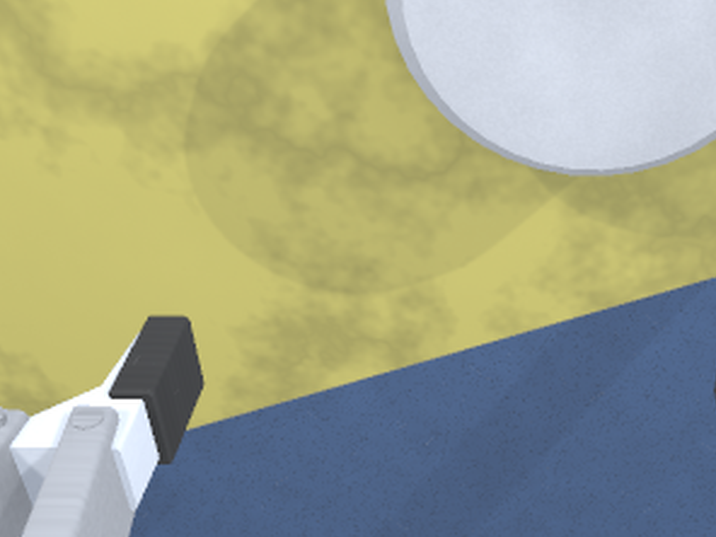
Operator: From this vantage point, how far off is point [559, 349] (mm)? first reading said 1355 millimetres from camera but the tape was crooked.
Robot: 1214
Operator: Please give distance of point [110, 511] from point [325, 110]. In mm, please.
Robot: 125
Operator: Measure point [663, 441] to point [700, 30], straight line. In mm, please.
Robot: 1195
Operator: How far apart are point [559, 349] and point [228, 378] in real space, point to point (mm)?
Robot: 951
